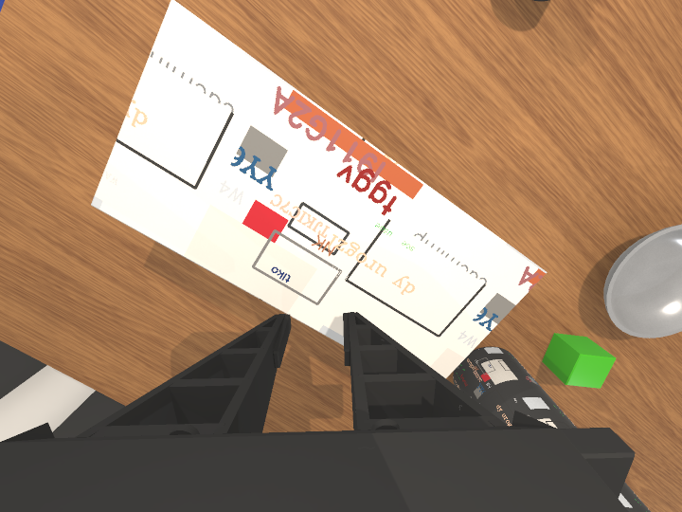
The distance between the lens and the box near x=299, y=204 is 113 mm.
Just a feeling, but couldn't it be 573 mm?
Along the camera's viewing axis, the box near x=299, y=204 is 113 mm out.
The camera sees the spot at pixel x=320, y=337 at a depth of 231 mm.
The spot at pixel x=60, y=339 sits 228 mm from the camera.
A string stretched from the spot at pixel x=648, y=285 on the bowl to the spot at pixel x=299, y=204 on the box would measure 266 mm.
